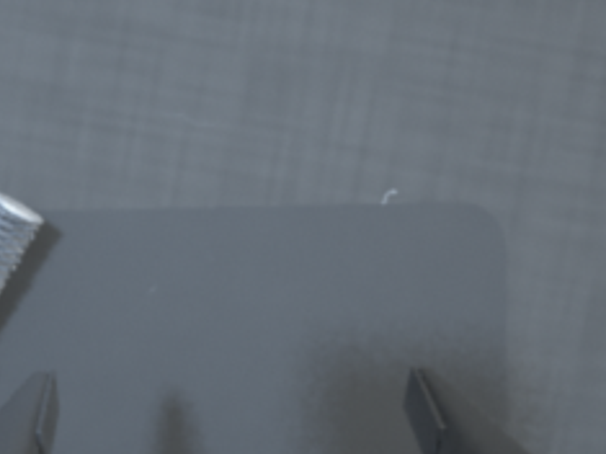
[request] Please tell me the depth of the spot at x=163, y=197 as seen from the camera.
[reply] About 7.6 inches.
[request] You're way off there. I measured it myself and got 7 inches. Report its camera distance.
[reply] 7 inches.
